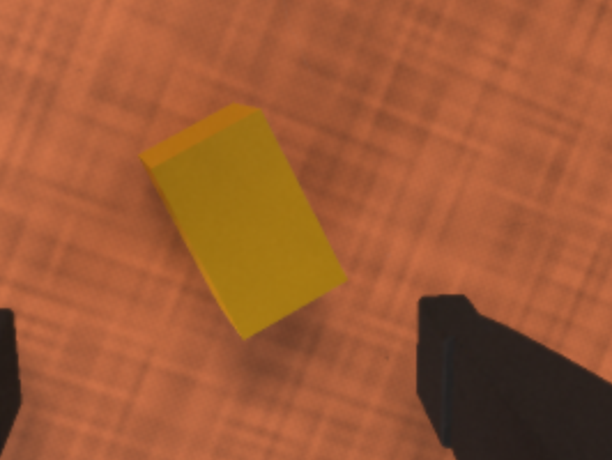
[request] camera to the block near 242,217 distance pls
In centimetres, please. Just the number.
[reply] 14.9
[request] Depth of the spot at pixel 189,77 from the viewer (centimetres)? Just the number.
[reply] 16.4
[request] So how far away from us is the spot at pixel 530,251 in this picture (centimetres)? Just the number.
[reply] 19.1
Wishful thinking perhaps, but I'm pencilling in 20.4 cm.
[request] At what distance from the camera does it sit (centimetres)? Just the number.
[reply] 19.1
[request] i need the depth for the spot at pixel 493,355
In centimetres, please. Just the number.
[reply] 13.3
